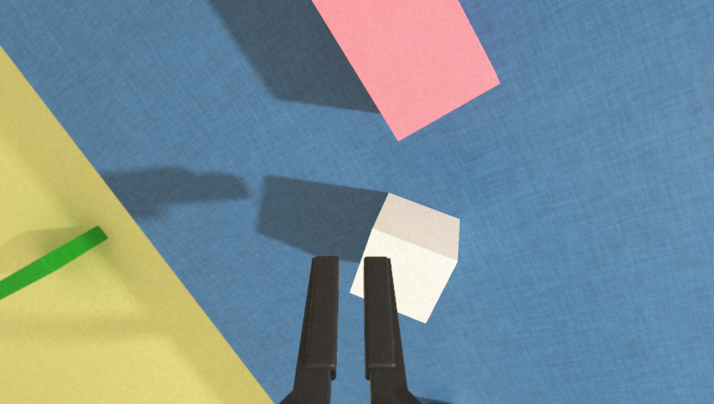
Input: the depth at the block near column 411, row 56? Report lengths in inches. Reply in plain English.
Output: It's about 4.6 inches away.
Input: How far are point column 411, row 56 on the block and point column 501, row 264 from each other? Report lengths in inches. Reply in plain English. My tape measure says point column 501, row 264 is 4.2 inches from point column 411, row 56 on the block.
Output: According to the information above, 4.2 inches.
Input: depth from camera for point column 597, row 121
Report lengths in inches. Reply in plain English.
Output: It's 5.6 inches away.
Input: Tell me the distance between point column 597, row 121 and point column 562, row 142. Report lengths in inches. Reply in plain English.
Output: I get 0.5 inches.
